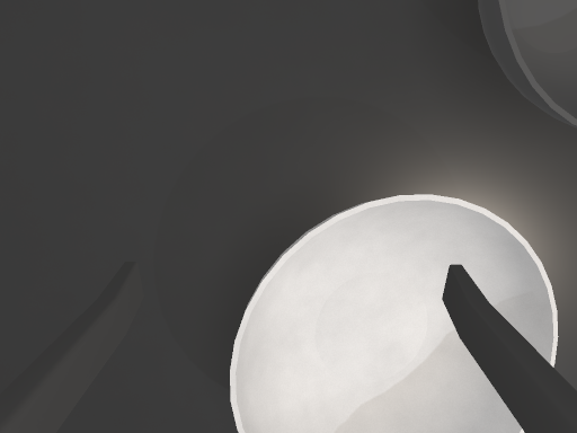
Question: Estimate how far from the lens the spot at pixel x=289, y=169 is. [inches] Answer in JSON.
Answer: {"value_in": 10.3}

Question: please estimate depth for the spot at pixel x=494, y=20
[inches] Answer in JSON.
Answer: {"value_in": 8.3}

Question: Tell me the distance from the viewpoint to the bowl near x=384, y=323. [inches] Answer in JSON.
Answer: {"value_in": 11.4}

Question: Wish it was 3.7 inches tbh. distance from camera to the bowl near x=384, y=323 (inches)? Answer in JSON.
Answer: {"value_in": 11.4}

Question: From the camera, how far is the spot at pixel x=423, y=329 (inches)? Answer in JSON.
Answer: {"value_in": 11.6}

